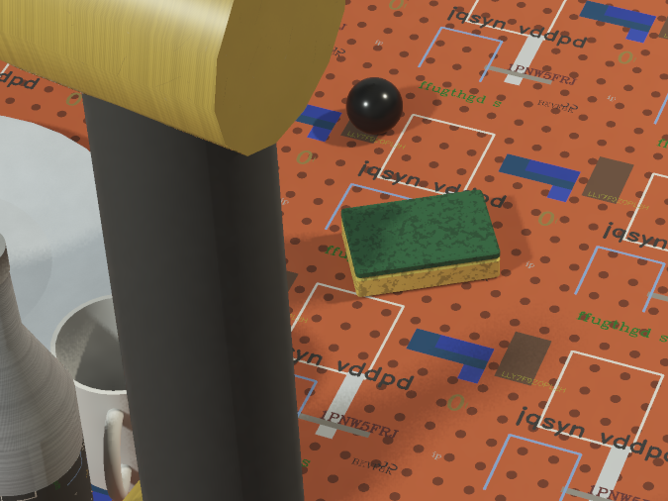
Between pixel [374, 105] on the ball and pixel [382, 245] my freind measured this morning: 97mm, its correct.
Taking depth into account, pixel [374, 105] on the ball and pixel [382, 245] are 97mm apart.
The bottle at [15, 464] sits 1038mm from the camera.
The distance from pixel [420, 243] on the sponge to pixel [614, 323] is 104mm.
